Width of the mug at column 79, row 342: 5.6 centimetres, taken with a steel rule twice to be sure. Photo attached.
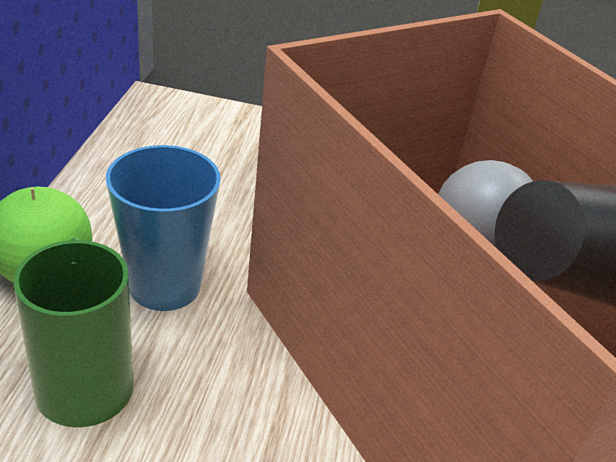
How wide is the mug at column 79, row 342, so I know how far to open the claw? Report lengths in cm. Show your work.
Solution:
Actual span = 5.6 cm (as stated)
Answer: 5.6 cm
